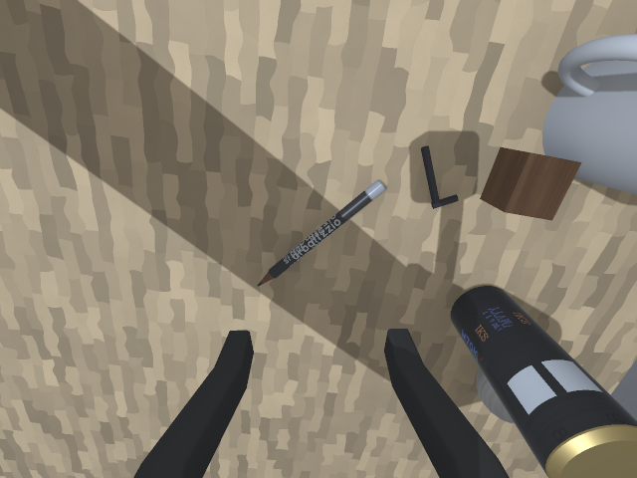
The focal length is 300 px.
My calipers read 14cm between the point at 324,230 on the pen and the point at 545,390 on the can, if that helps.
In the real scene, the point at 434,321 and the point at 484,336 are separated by 5.1cm, point to point.
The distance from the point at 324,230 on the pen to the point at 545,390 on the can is 14cm.
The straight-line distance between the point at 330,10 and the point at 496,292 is 20.3cm.
